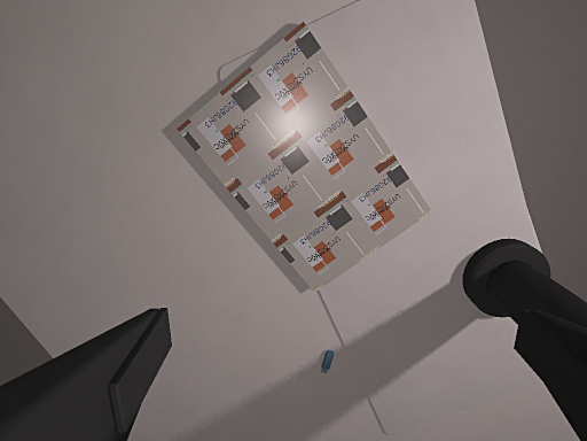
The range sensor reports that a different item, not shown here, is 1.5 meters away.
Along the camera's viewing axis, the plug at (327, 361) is 0.455 meters out.
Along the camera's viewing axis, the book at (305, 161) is 0.376 meters out.
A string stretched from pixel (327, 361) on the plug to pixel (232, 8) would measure 0.396 meters.
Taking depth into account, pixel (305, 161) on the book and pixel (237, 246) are 0.122 meters apart.
